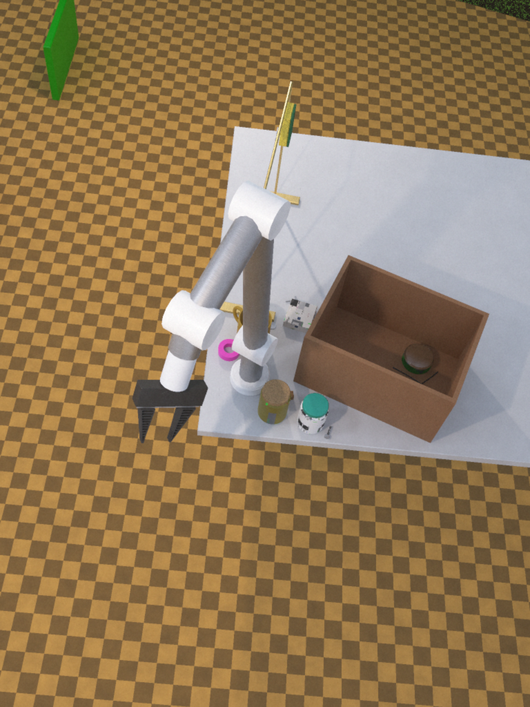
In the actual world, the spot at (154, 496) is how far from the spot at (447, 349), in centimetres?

119

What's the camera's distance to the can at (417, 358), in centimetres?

209

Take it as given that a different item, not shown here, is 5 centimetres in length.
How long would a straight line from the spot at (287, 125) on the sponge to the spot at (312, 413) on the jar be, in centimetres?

76

